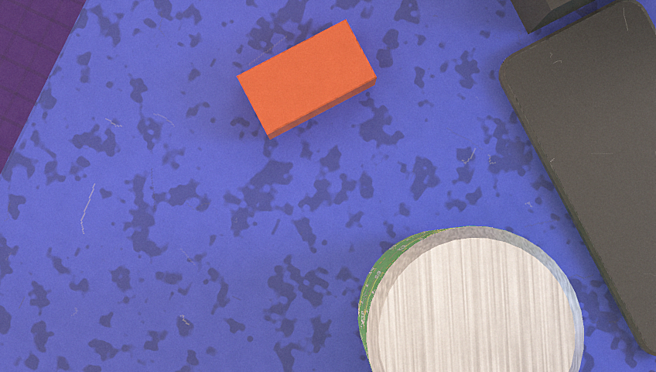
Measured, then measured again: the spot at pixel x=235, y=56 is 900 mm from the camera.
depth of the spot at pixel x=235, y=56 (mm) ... 900
